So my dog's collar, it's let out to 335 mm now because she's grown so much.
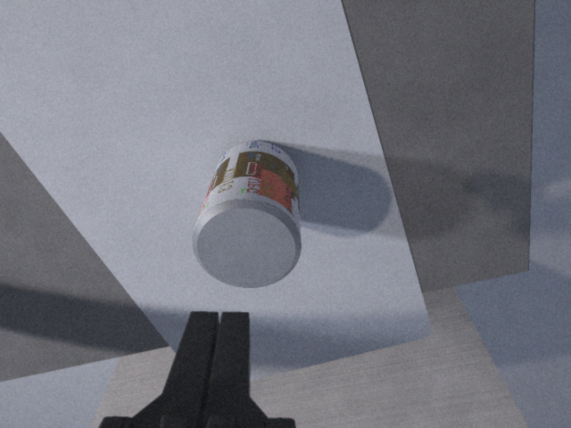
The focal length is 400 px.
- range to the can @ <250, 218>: 251 mm.
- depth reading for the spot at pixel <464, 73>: 312 mm.
